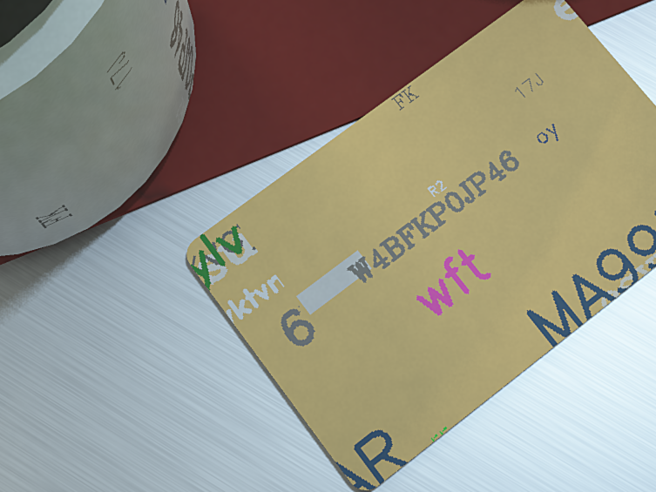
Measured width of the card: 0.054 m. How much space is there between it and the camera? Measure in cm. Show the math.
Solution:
Physical span = 5.4 cm (given)
Edges: (365, 115), (550, 349)
Apparent span = sqrt((550 - 365)^2 + (349 - 115)^2) = 298 px
Focal length ≈ 1440 px
Depth = focal length * physical span / apparent span = 1440 * 5.4 / 298 = 26.1 cm
